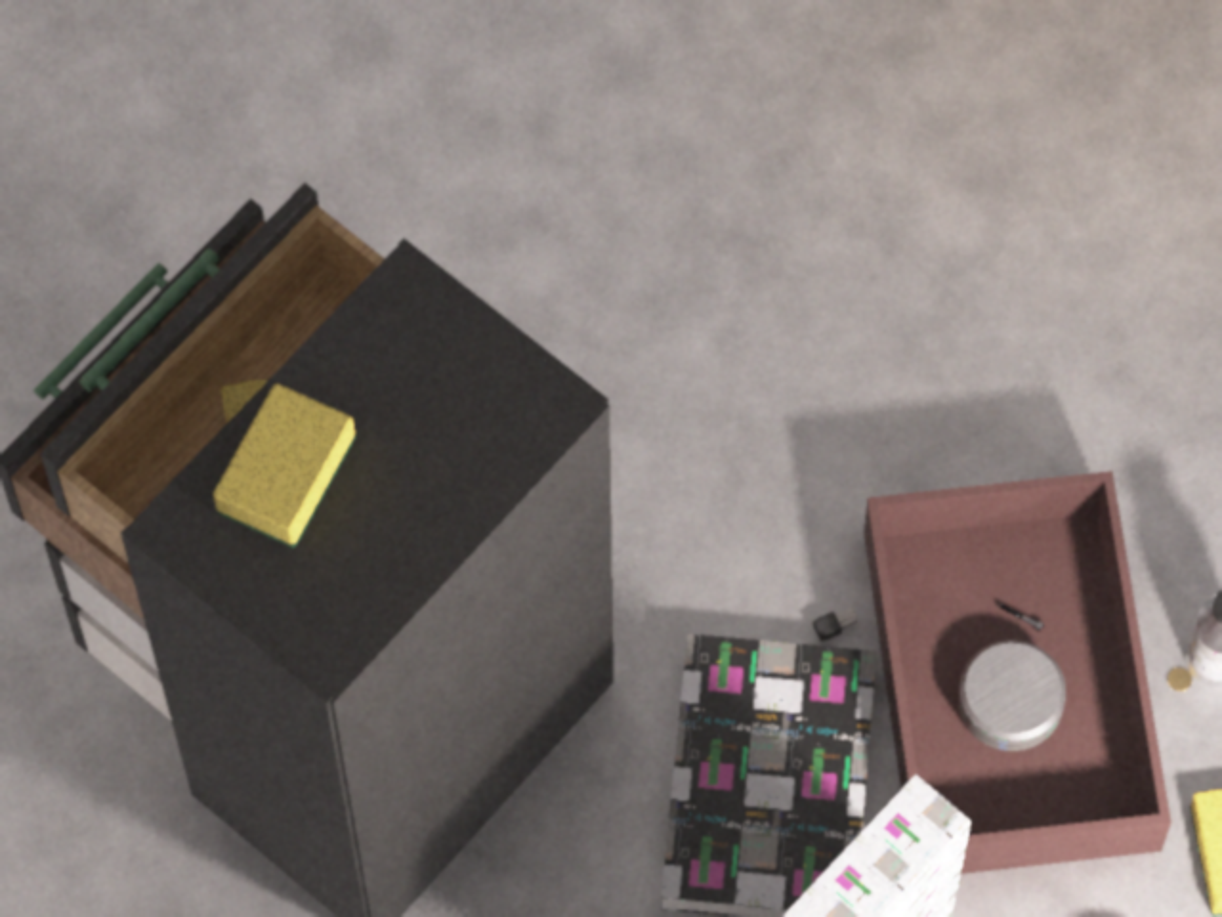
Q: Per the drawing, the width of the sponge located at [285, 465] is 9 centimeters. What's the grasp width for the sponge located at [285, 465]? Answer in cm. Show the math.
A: Physical size = 9.0 cm (your figure)
No estimate is needed, so the answer is 9.0 cm.
